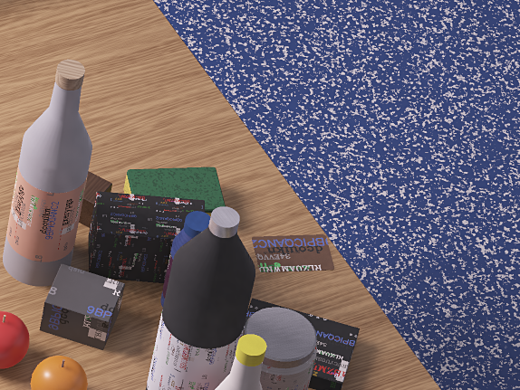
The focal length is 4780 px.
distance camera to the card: 5.4 metres.
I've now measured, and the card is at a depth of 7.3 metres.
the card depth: 7.3 metres.
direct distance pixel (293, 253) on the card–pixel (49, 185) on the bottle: 0.5 metres.
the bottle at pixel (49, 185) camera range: 7 metres.
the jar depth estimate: 6.9 metres.
